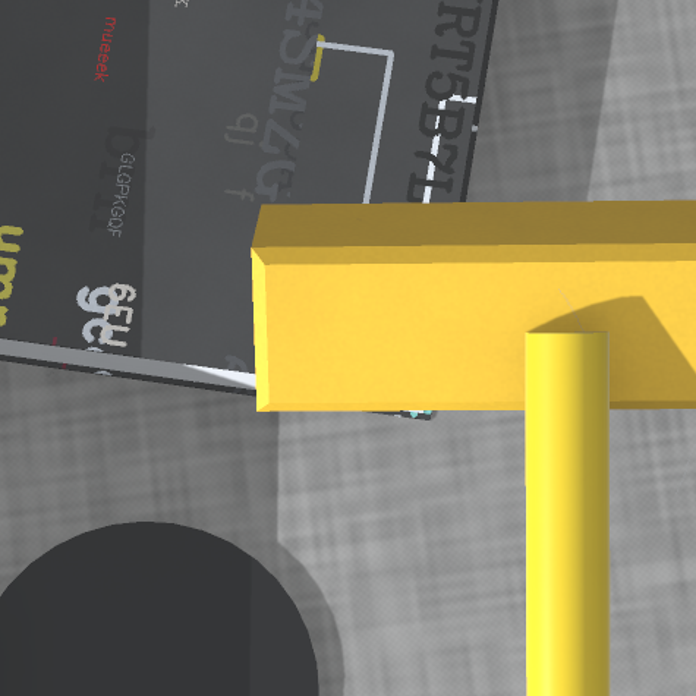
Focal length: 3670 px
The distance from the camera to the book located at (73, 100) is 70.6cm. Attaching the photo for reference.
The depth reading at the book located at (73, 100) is 70.6cm.
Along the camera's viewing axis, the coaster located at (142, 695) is 68.2cm out.
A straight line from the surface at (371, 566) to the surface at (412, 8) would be 10.8cm long.
